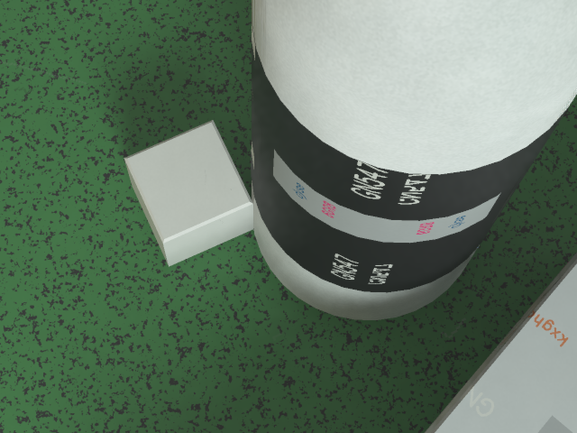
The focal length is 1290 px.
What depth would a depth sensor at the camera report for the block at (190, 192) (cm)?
40.1

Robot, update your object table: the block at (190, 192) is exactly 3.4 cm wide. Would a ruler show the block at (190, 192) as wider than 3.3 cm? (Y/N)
Y

